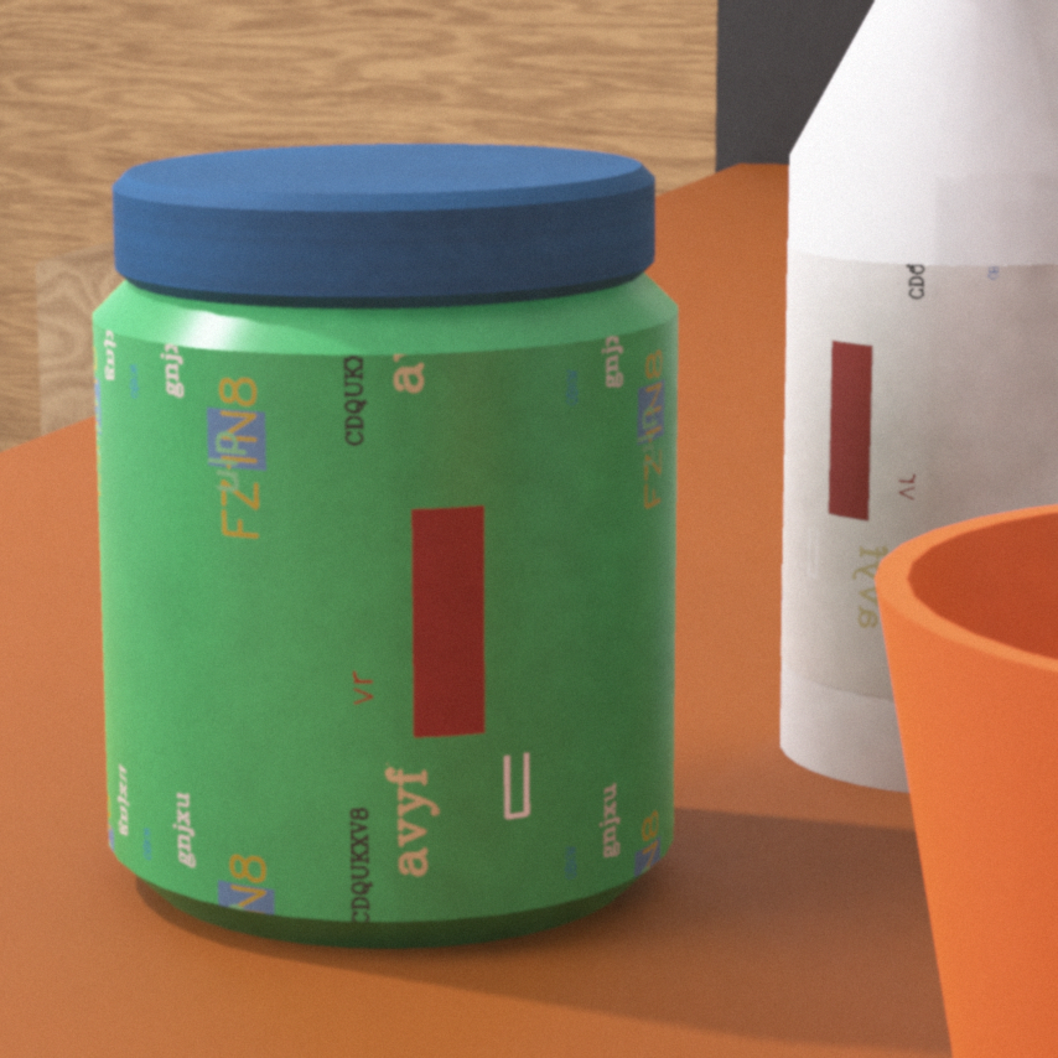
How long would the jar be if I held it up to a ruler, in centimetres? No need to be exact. 12 centimeters.
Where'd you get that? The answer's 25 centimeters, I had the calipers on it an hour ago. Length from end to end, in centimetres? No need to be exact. 25 centimeters.
